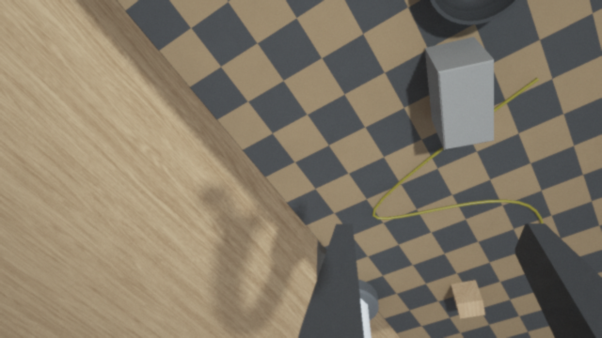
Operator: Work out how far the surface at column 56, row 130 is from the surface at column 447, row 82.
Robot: about 132 cm
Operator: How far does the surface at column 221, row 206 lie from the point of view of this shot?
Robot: about 148 cm
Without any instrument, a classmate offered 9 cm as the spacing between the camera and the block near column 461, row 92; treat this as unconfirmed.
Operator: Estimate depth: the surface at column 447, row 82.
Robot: about 35 cm
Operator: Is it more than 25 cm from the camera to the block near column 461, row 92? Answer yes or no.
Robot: yes
